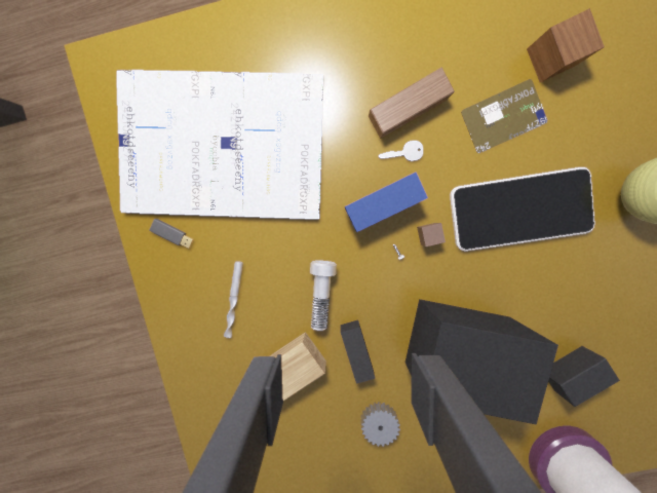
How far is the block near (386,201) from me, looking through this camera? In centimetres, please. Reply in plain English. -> Looks like 33.4 cm.
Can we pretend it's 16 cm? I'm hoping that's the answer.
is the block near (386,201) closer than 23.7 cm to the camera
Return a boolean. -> False
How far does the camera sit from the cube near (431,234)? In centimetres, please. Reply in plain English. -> Approximately 35.1 cm.
